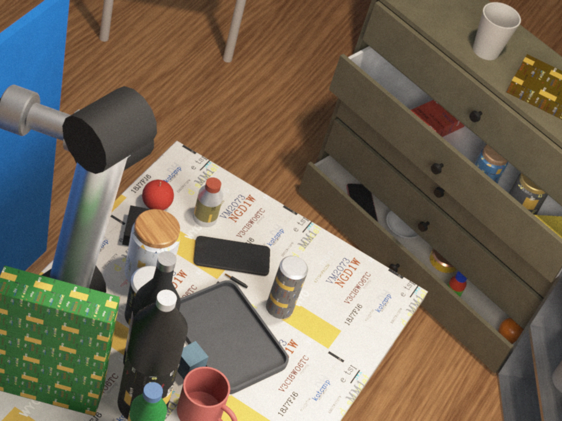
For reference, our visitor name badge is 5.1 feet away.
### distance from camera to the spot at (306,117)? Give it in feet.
About 11.4 feet

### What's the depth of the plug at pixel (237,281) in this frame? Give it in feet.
About 7.3 feet

